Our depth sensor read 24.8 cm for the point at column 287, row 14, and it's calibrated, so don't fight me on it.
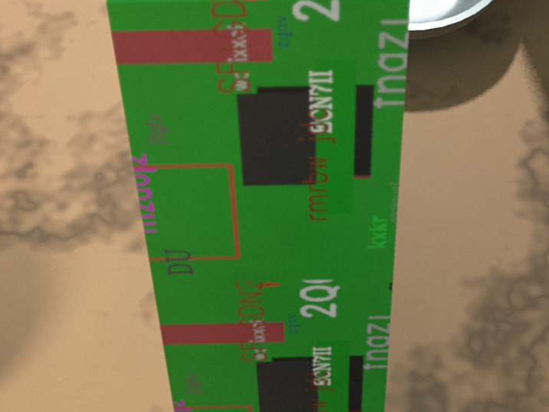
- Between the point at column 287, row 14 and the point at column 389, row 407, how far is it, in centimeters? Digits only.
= 27.4
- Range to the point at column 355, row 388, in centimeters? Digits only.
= 34.6
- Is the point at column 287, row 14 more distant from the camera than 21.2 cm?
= yes
